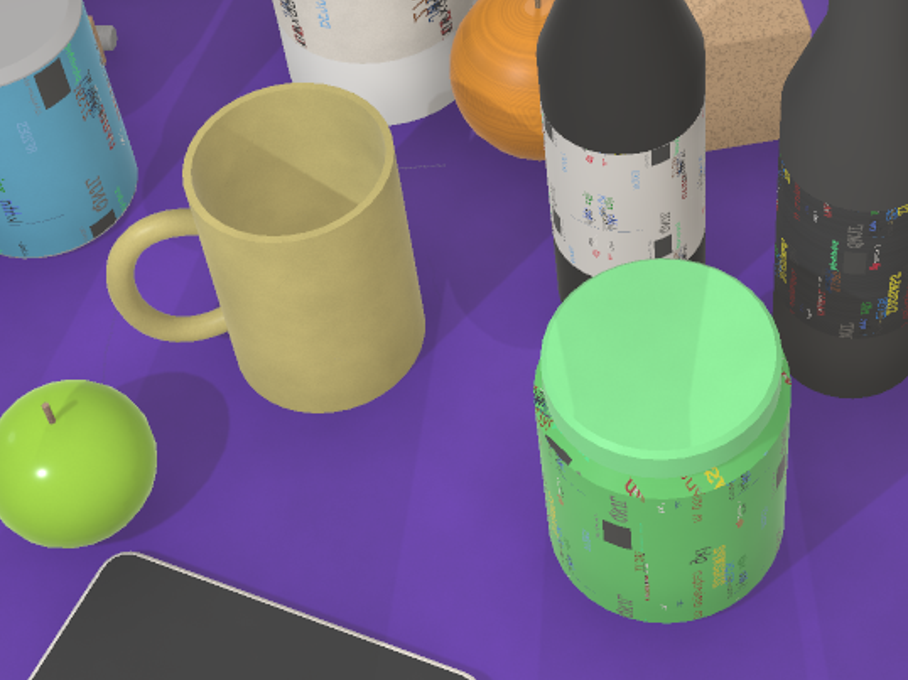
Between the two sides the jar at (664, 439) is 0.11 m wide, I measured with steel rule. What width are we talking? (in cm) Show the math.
Real size ≈ 11.0 cm (given)
Answer: 11.0 cm
